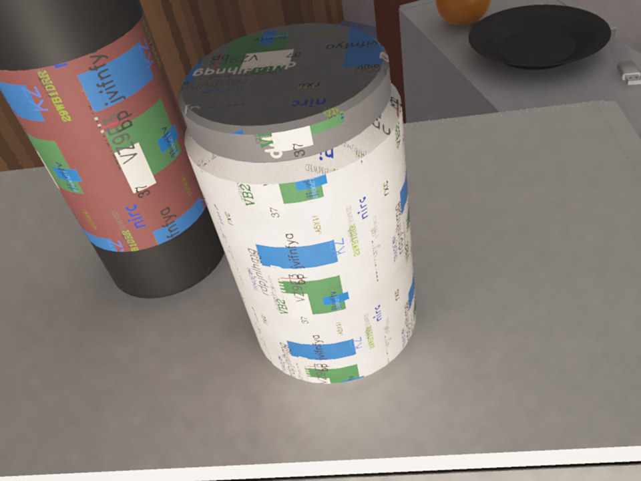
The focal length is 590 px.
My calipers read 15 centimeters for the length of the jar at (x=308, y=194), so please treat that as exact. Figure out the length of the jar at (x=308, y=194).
15 centimeters
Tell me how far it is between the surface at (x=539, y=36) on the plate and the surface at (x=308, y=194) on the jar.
Around 52.1 centimeters
